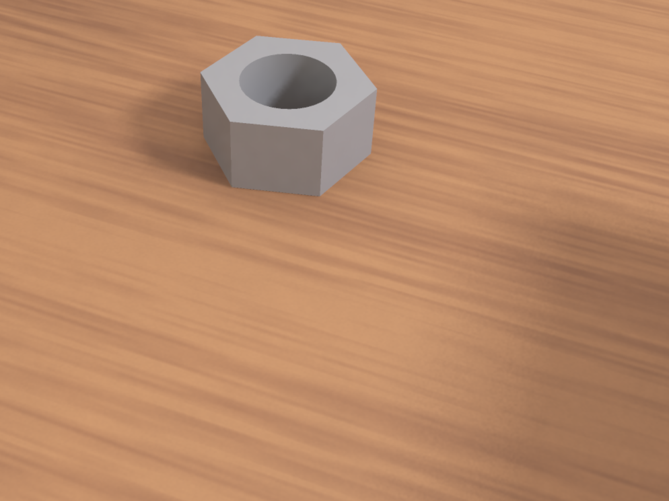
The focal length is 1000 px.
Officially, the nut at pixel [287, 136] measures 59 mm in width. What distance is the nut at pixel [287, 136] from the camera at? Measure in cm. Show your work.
Physical size ≈ 5.9 cm, as given
Opposite edges: (202, 108), (373, 123)
Size in pixels = √((373 - 202)² + (123 - 108)²) = 172 px
Depth = focal length × physical size / size in pixels = 1000 × 5.9 / 172 = 34.3 cm
